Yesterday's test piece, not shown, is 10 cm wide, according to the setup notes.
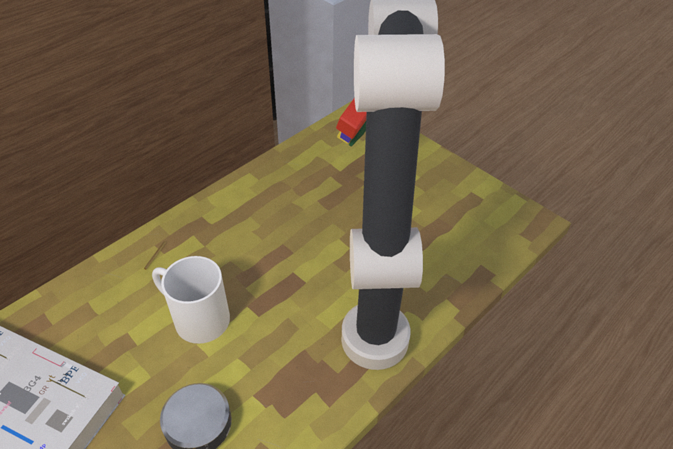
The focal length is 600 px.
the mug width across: 8 cm
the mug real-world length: 12 cm
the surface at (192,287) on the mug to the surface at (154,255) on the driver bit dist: 12 cm
